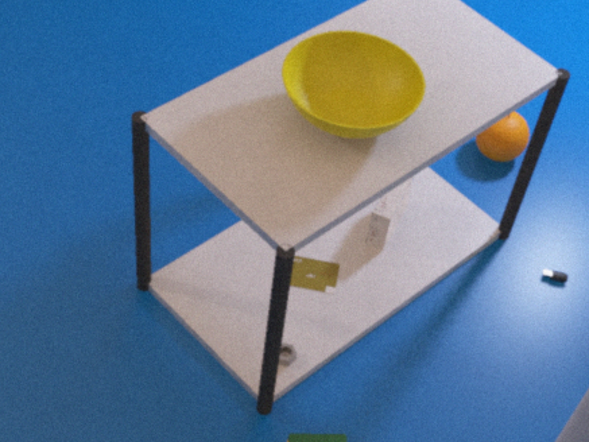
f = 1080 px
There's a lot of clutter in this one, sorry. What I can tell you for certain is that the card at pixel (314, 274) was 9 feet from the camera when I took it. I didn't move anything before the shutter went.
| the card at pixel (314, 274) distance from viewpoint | 9 feet |
